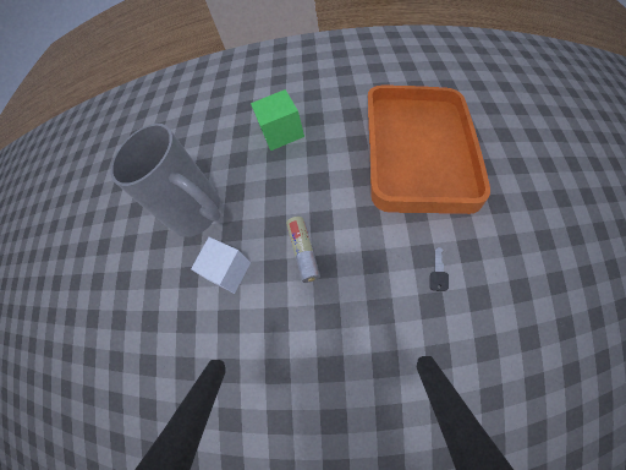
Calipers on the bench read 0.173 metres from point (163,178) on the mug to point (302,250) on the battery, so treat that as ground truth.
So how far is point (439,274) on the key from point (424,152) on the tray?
0.174 metres
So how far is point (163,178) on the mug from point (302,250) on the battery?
0.173 metres
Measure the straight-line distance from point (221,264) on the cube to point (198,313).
0.081 metres
